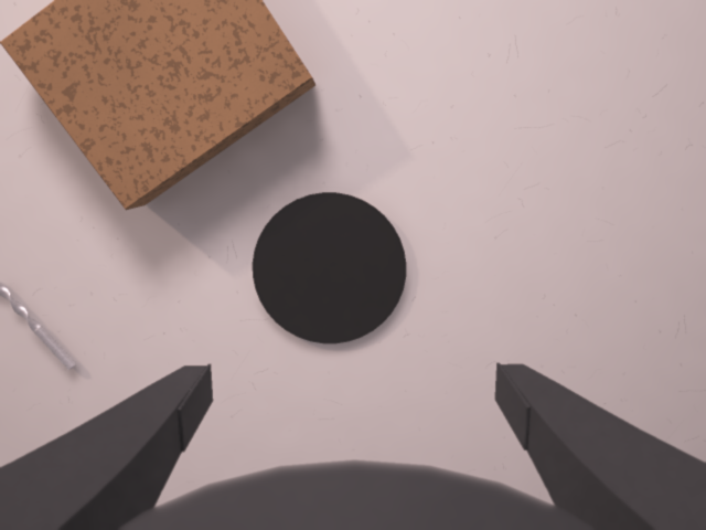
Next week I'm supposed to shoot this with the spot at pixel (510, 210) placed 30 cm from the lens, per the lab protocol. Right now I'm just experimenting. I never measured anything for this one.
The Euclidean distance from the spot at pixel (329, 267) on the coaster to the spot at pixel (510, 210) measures 11.2 cm.
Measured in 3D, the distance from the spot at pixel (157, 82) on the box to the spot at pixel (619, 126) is 25.5 cm.
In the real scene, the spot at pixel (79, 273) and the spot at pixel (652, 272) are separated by 34.5 cm, point to point.
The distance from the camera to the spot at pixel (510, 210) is 32.2 cm.
